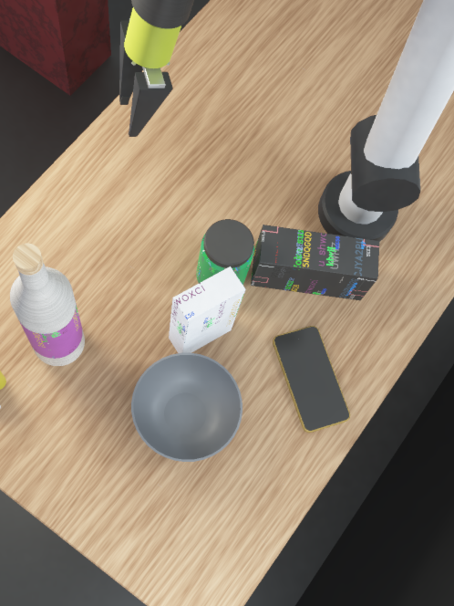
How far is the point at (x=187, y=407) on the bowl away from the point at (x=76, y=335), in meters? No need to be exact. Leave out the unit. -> 0.19
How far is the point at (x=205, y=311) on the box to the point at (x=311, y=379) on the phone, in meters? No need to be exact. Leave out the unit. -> 0.24
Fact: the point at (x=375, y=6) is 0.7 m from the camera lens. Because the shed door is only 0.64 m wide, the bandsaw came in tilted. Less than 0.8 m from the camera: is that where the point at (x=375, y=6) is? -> Yes.
